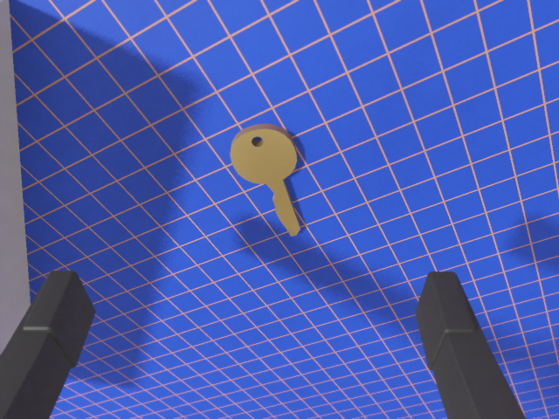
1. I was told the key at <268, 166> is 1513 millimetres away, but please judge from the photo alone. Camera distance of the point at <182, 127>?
About 152 millimetres
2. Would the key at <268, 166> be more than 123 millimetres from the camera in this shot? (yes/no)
Yes
